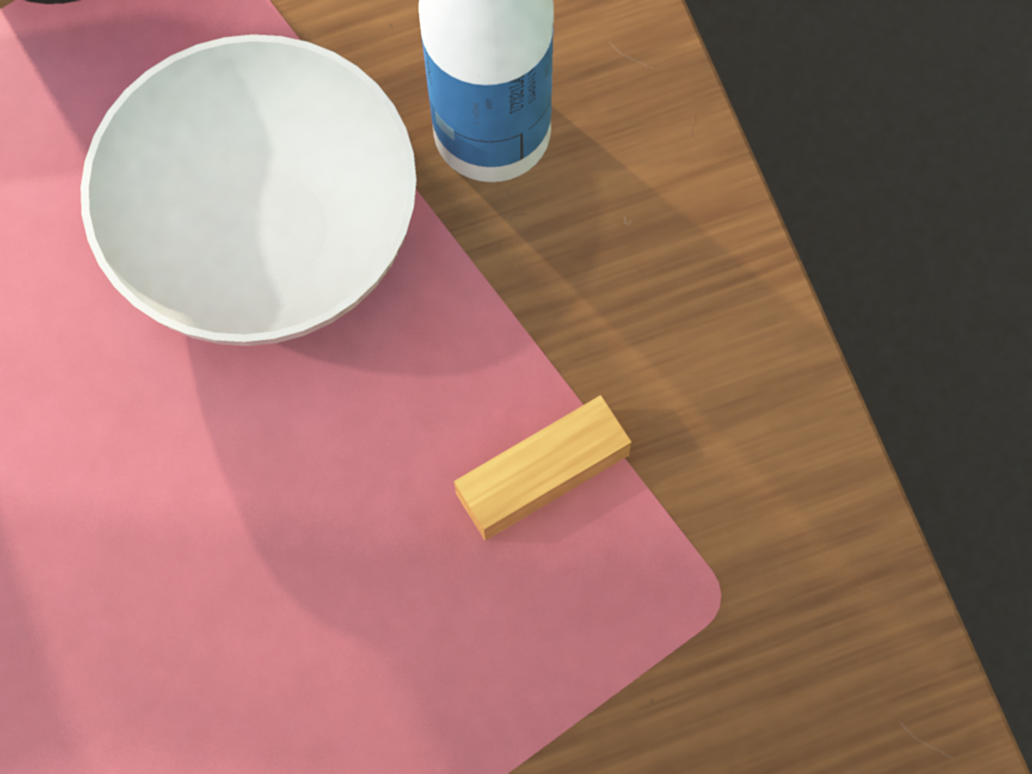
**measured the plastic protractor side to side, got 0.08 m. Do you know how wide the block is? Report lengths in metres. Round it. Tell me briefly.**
About 0.03 m across.

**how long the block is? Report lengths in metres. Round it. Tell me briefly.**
I make the block about 0.07 m.

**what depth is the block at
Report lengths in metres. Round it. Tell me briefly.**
That's 0.71 m.

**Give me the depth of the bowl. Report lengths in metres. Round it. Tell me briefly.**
Depth: 0.77 m.

